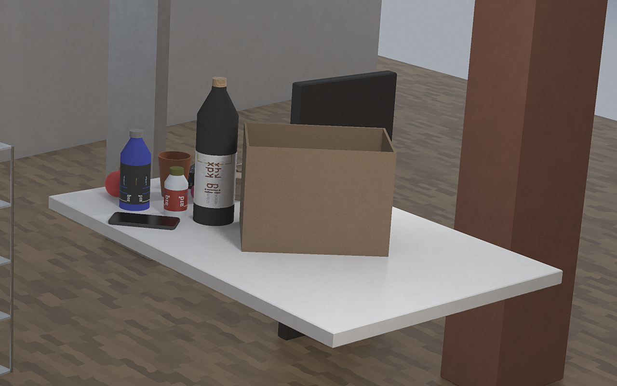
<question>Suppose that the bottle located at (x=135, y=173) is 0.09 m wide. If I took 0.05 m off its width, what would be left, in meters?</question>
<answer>It works out to 0.04 m.</answer>
